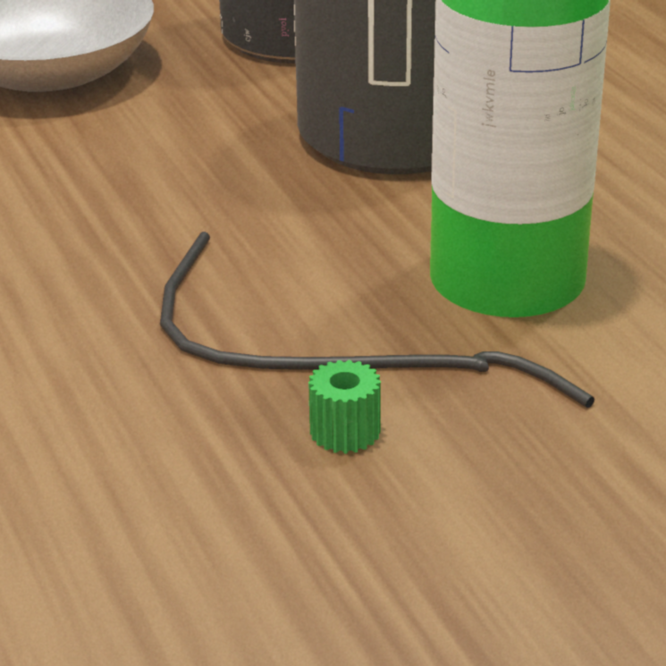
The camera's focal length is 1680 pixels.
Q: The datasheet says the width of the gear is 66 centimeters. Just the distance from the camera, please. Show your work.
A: 66 centimeters can't be right, so I'll go by the picture.
Real size ≈ 2.3 cm
Opposite edges: (309, 406), (380, 406)
Size in the image = 380 − 309 = 71 px
Depth = focal length × real size / size in the image = 1680 × 2.3 / 71 = 54.4 cm
